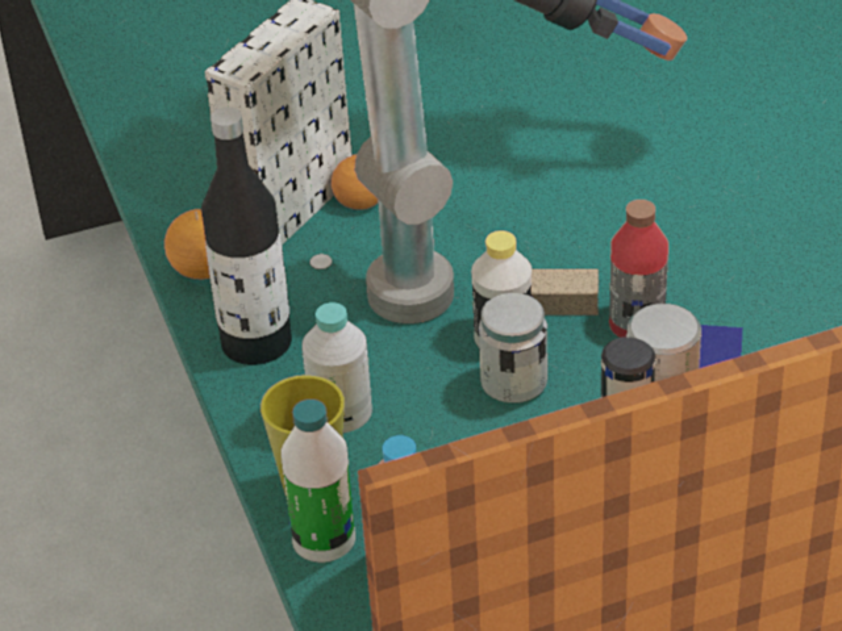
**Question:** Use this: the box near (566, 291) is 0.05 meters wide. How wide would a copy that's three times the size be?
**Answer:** 0.15 meters

